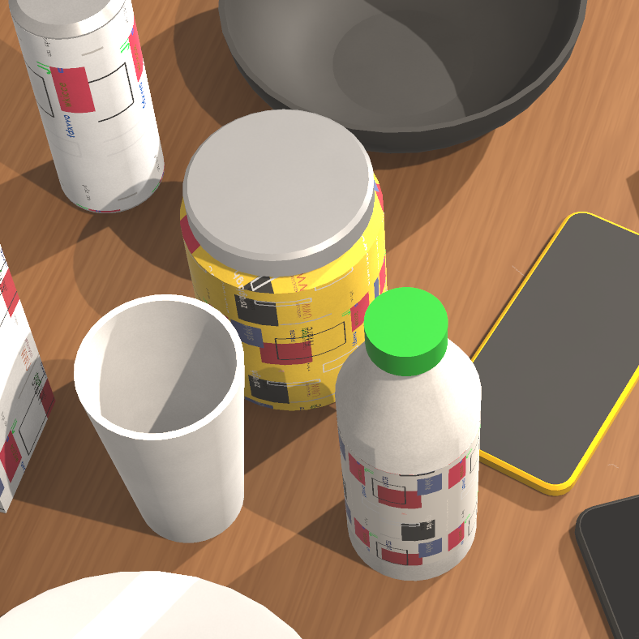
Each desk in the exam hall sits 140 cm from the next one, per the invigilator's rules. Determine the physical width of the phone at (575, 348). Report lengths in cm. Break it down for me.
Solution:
Distance from the camera: about 78.8 cm
Opposite edges: (504, 309), (632, 387)
Size in the image = sqrt((632 - 504)^2 + (387 - 309)^2) = 150 px
Focal length: about 1750 px
Physical size = distance from the camera * size in the image / focal length = 78.8 * 150 / 1750 = 6.8 cm
